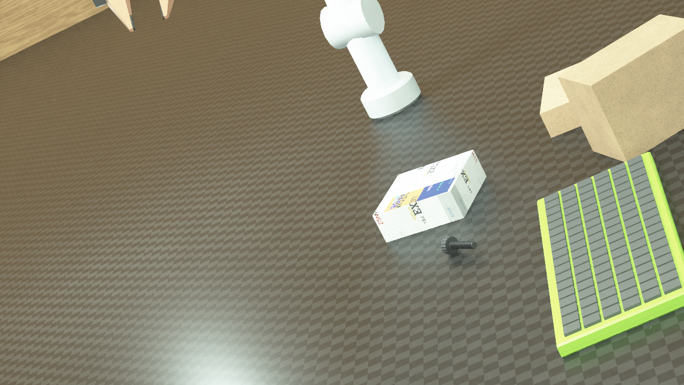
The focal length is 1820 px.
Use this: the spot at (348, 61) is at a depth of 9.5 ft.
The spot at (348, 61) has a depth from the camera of 9.5 ft.
